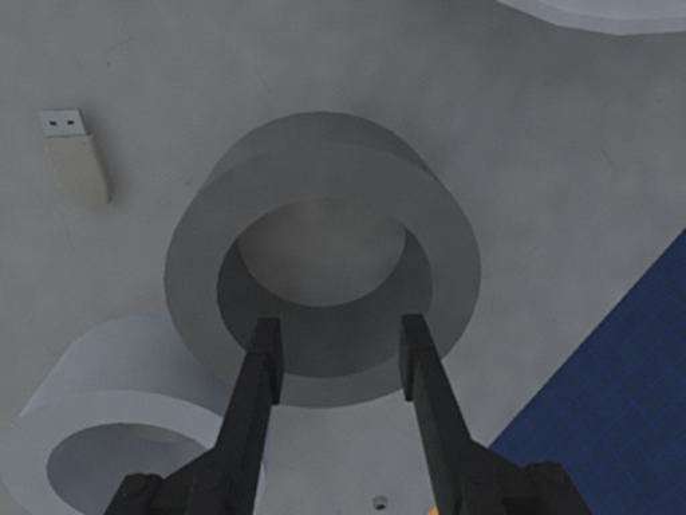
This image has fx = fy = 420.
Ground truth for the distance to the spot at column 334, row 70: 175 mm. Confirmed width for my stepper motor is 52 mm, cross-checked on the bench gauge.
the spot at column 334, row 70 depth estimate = 175 mm
